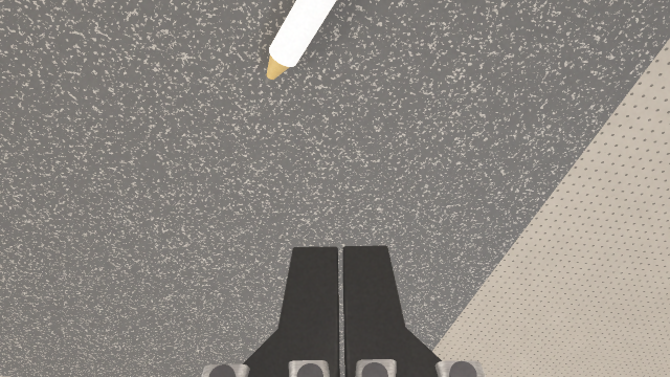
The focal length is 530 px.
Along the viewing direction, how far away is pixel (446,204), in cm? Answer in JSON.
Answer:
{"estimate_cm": 43.2}
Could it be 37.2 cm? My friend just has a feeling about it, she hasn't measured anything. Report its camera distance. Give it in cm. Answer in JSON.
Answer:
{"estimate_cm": 43.2}
